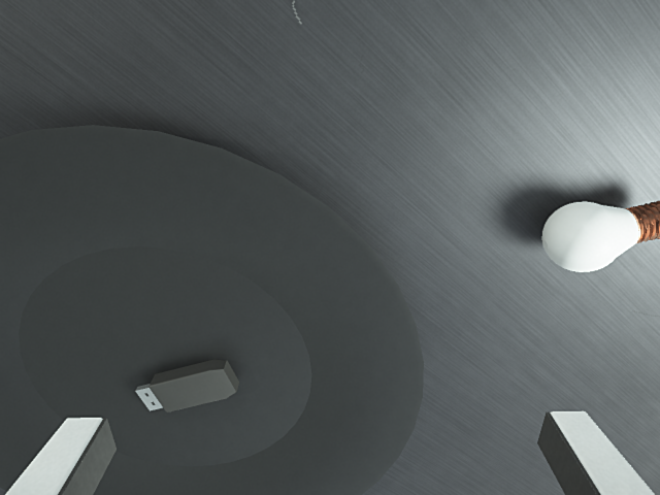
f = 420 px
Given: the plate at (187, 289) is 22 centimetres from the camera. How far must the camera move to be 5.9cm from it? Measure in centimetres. 16.1
